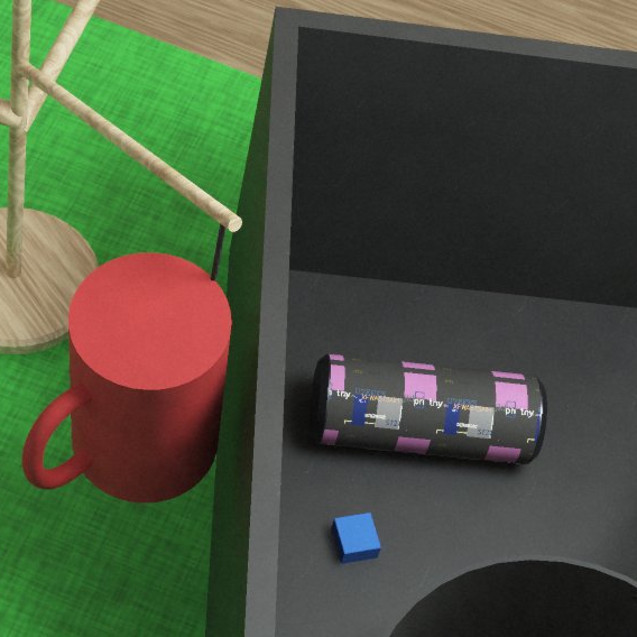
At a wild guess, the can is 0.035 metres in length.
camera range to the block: 1.044 metres.
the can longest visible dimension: 0.137 metres.
